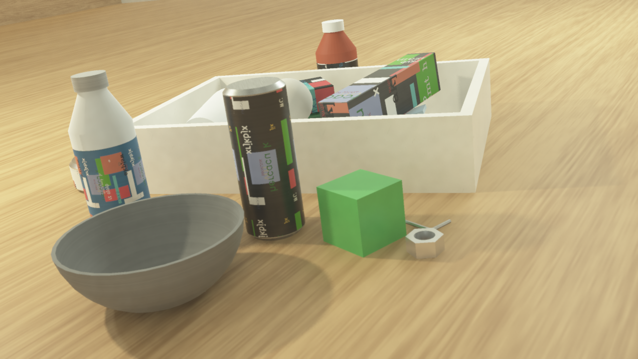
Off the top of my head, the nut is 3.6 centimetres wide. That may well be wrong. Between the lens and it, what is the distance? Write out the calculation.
Actual size: about 2.8 cm
Opposite edges: (406, 244), (443, 242)
Apparent size = sqrt((443 - 406)^2 + (244 - 242)^2) = 37 px
Focal length: about 650 px
Distance from the camera = focal length * actual size / apparent size = 650 * 2.8 / 37 = 49.2 cm
